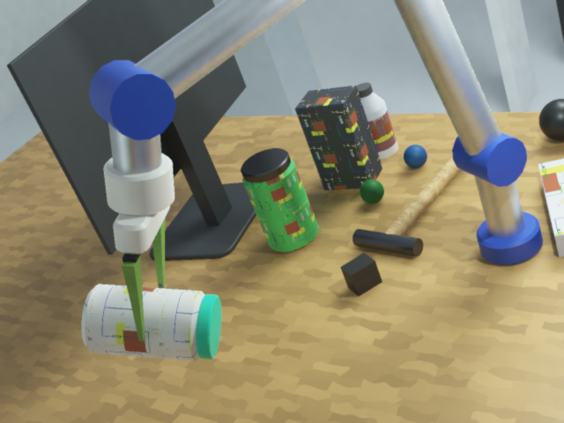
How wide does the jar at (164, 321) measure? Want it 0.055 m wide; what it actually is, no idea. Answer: 0.076 m
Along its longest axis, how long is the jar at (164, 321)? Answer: 0.155 m
